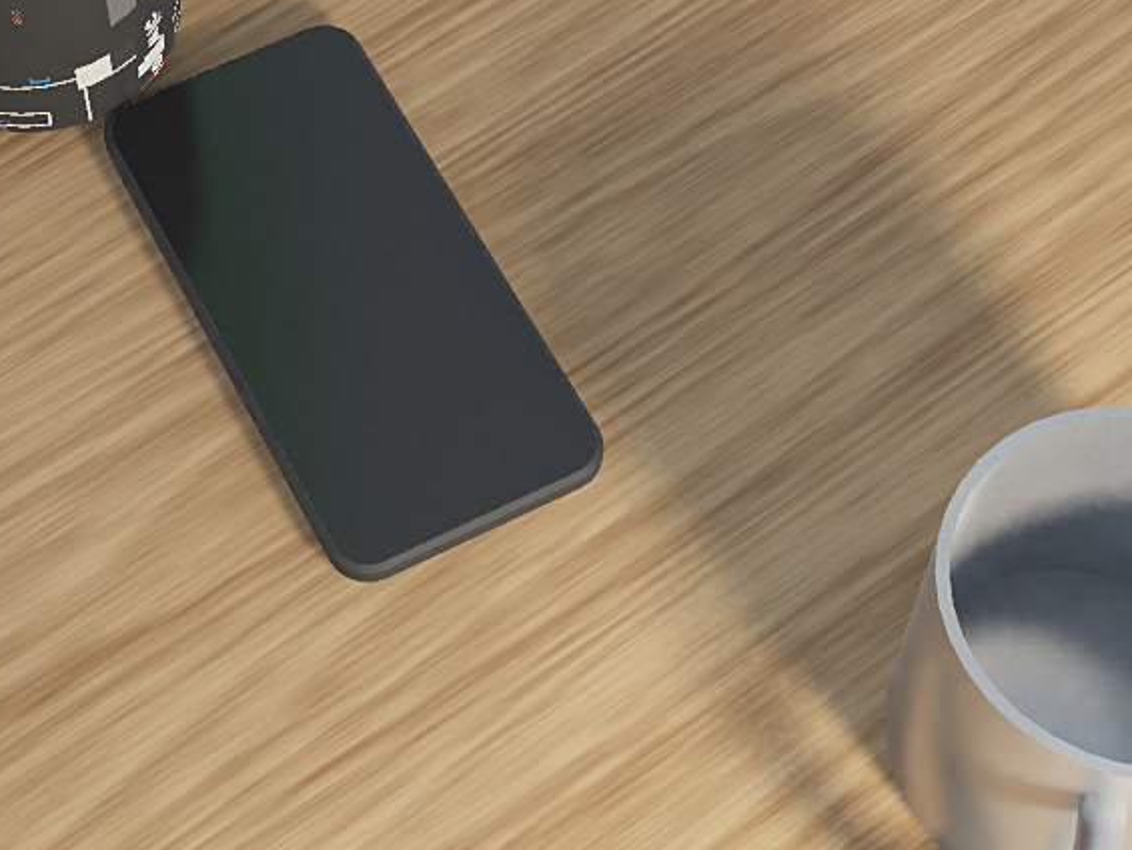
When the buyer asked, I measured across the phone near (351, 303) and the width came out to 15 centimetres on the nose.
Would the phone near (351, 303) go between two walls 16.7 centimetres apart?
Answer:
yes
